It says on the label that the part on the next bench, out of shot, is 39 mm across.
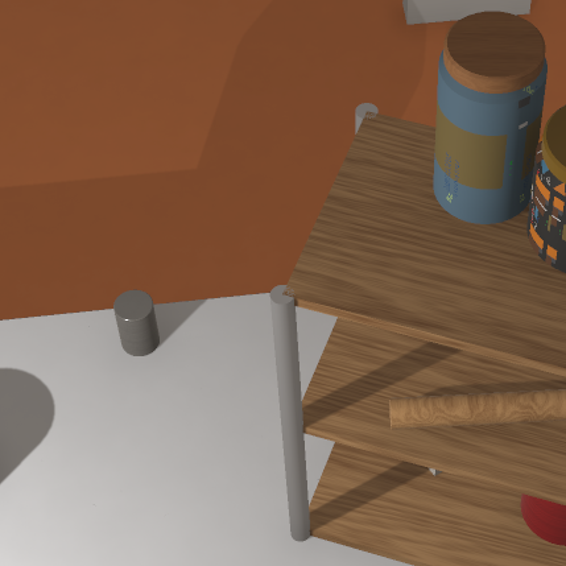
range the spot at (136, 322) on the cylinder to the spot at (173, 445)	120 mm
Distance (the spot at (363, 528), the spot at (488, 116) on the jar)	461 mm
